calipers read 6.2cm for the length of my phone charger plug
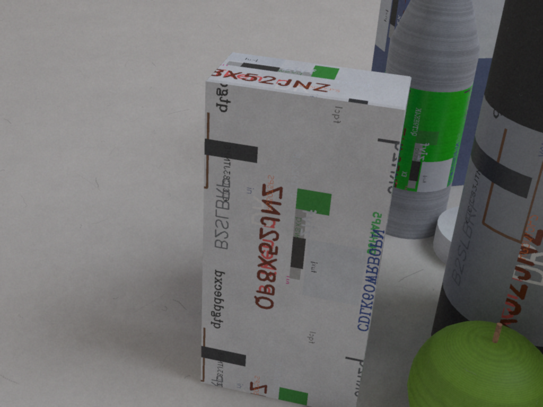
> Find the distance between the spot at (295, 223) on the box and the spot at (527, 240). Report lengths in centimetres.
11.5 cm
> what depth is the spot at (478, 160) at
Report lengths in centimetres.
36.3 cm
